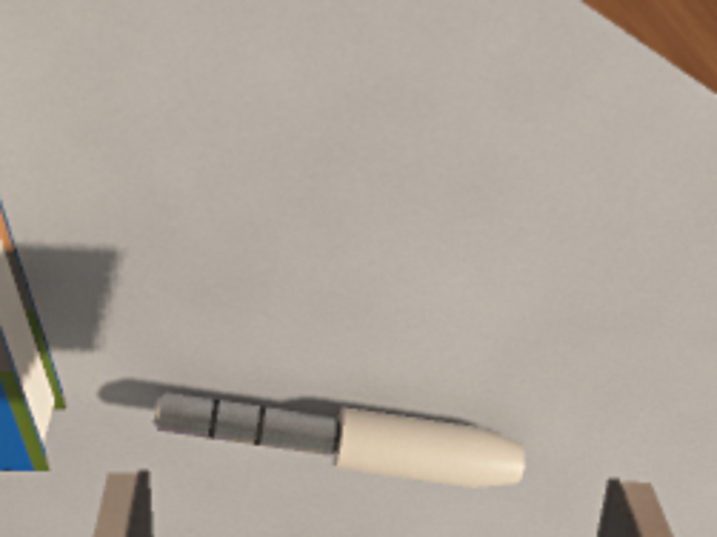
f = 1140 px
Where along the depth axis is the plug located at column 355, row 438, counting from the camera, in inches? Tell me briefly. Depth: 7.1 in.
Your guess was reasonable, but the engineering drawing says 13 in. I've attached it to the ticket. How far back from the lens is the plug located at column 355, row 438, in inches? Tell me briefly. It's 13 in away.
